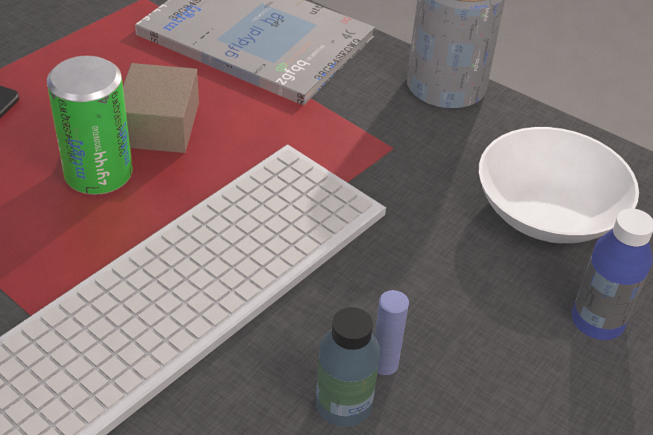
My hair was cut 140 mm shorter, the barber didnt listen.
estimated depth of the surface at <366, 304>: 879 mm
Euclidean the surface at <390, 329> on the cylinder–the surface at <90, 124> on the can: 334 mm
